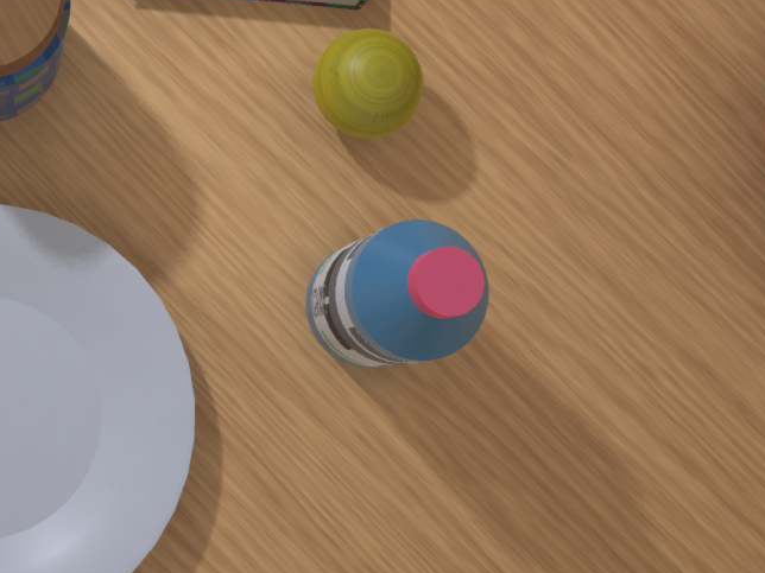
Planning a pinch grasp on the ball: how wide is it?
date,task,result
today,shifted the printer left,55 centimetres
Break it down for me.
Distance ≈ 75.3 cm
Endpoints: (313, 83), (422, 83)
Size in pixels = 422 − 313 = 109 px
Focal length ≈ 1490 px
Physical size = distance × size in pixels / focal length = 75.3 × 109 / 1490 = 5.5 cm
